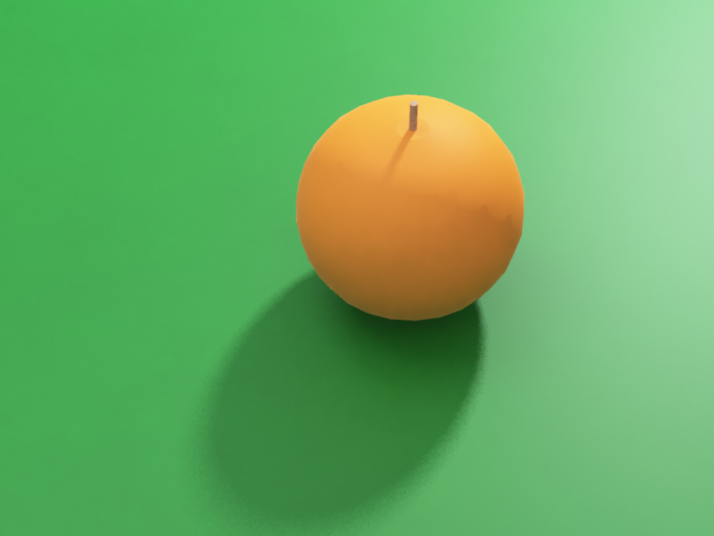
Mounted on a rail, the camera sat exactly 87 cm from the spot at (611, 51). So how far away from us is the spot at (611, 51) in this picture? You said it's 87 cm.
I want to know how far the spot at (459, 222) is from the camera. 71 cm from the camera.
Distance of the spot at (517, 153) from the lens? The depth is 82 cm.
